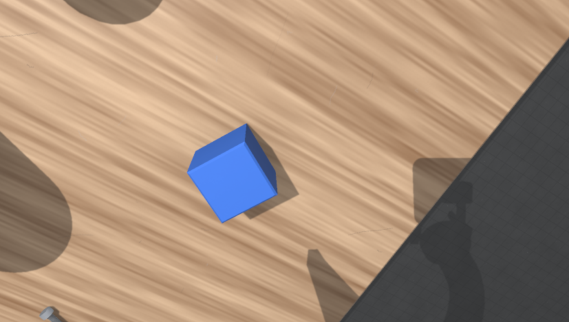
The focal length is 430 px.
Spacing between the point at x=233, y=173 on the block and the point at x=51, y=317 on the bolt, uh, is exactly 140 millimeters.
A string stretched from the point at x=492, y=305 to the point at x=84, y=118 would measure 1280 millimeters.
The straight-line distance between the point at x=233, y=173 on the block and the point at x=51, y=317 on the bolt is 140 millimeters.
